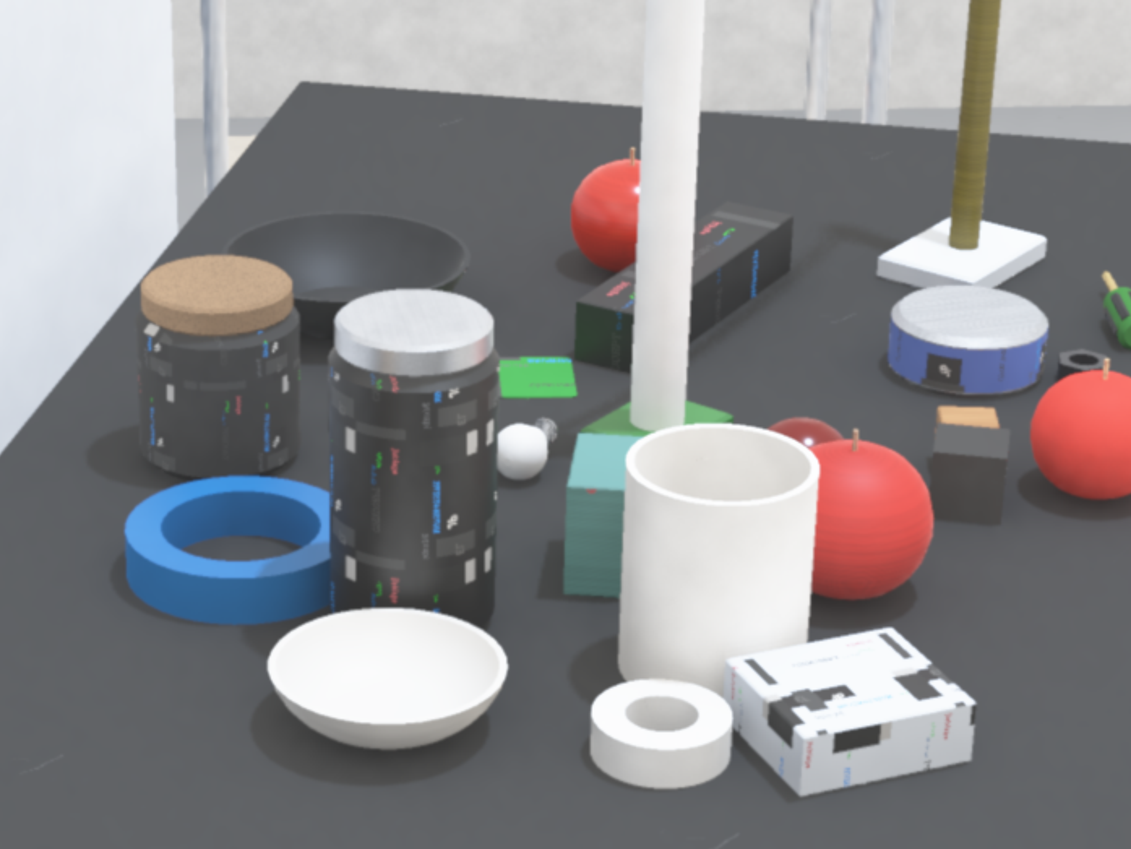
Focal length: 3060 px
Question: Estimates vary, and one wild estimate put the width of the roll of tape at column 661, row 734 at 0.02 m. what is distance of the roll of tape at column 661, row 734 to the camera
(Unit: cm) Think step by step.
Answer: Physical span: about 5.9 cm
Edge pixels: (591, 734), (731, 734)
Span in the image = 731 - 591 = 140 px
Depth = focal length * physical span / span in the image = 3060 * 5.9 / 140 = 129.0 cm
